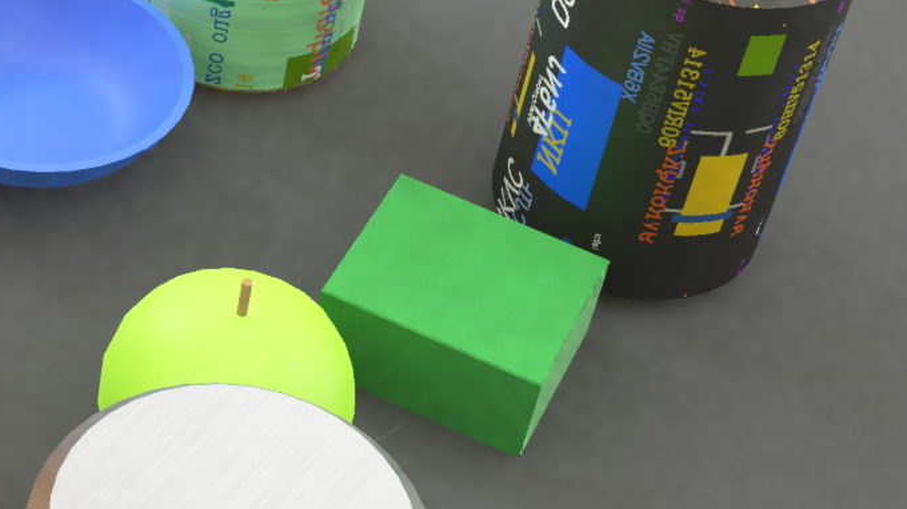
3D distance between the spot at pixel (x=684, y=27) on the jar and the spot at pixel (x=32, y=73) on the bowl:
19.3 cm
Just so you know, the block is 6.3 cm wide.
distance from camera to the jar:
56.4 cm
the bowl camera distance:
66 cm
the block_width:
6.3 cm
